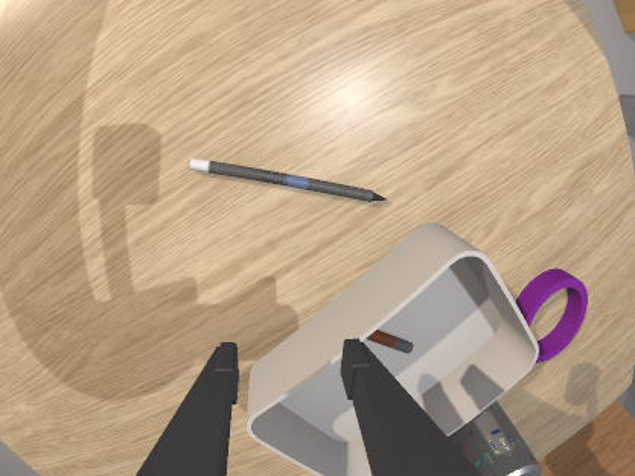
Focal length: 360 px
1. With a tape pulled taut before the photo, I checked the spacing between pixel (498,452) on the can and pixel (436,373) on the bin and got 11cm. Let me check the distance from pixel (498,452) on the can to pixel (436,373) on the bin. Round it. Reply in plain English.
Straight-line distance, pixel (498,452) on the can to pixel (436,373) on the bin: 11cm.
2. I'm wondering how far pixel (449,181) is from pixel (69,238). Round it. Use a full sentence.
The 3D distance between pixel (69,238) and pixel (449,181) comes to 33cm.
